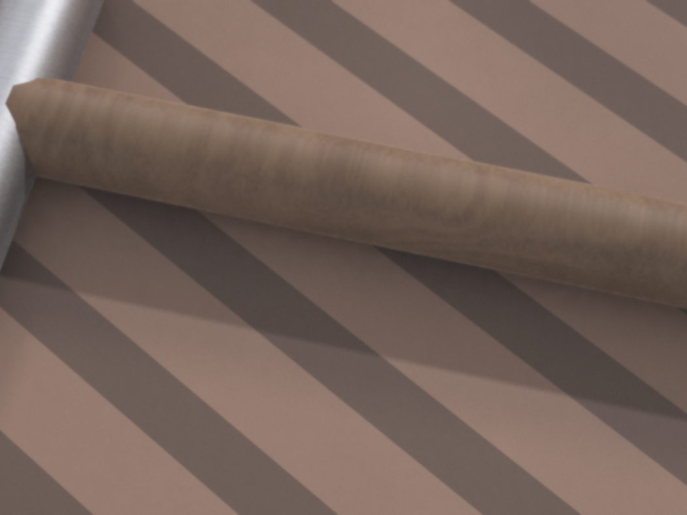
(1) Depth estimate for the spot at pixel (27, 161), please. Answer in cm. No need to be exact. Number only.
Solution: 33
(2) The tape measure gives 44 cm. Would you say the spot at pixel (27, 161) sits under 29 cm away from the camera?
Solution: No.
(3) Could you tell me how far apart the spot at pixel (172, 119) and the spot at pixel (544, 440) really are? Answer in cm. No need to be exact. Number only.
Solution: 16
